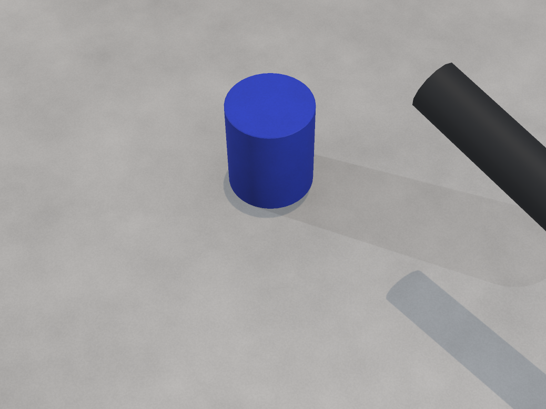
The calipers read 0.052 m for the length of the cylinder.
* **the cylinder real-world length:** 0.052 m
